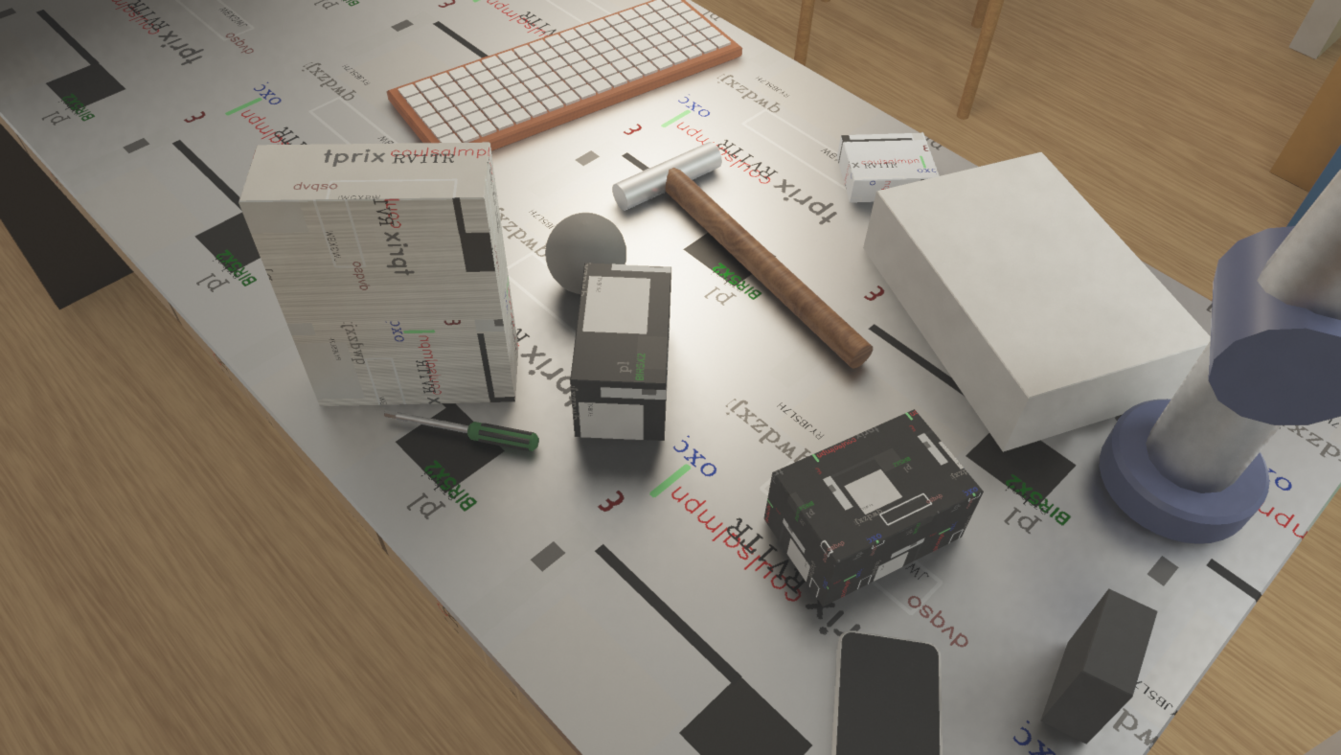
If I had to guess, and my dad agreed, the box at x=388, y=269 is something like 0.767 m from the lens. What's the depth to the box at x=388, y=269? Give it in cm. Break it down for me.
Actual size ≈ 16.0 cm
Endpoints: (268, 276), (506, 270)
Size in the image = √((506 - 268)² + (276 - 270)²) = 238 px
Focal length ≈ 1030 px
Depth = focal length × actual size / size in the image = 1030 × 16.0 / 238 = 69.2 cm
